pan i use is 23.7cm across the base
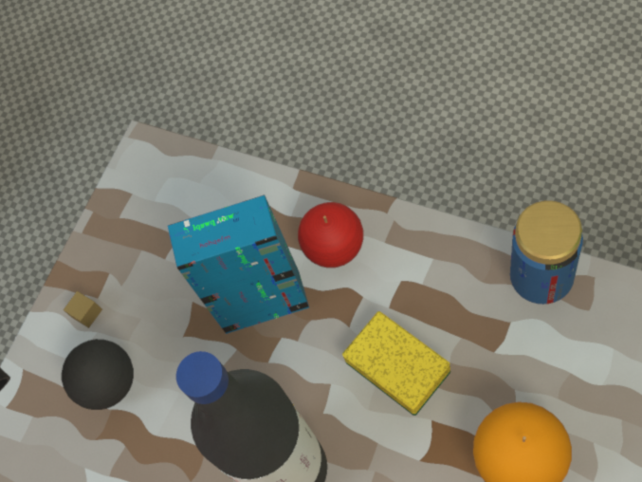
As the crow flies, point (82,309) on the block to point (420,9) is 121.5cm.
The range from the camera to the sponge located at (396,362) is 87.4cm.
